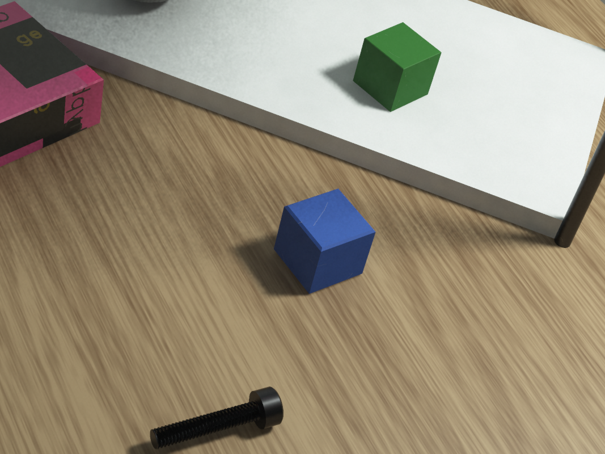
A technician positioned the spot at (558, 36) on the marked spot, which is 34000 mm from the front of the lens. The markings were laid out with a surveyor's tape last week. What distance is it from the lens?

That 34000 mm doesn't fit this picture. I'd estimate 697 mm.

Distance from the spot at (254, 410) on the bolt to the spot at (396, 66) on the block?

204 mm.

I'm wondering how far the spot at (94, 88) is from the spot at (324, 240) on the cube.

134 mm.

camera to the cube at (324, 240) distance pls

527 mm.

